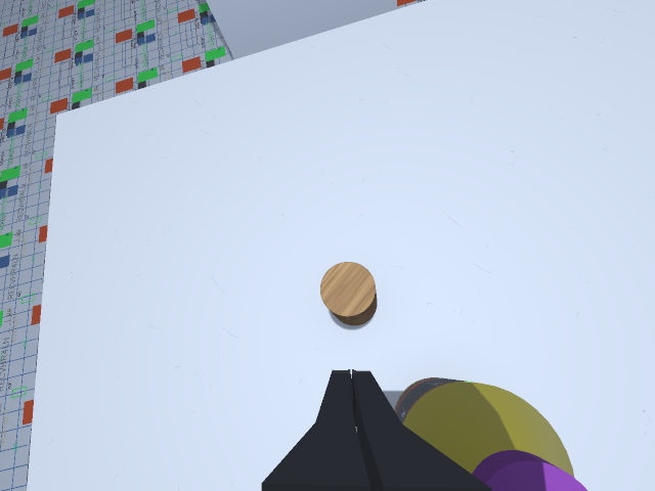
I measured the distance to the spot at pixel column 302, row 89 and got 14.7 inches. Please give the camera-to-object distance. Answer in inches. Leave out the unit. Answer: 14.7
